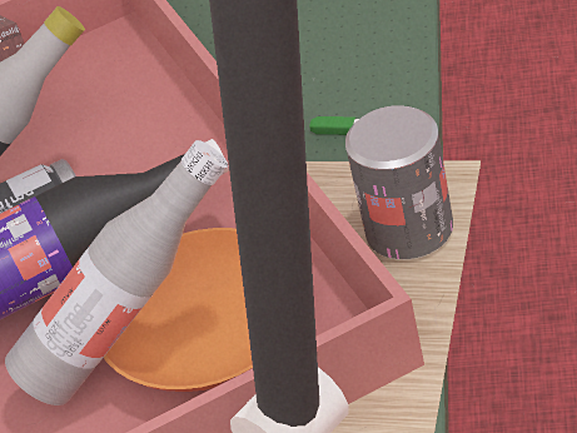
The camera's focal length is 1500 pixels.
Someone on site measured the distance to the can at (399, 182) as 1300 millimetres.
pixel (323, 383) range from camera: 1090 millimetres
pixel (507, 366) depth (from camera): 2320 millimetres
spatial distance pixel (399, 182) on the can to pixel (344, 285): 119 millimetres
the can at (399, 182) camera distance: 1300 millimetres
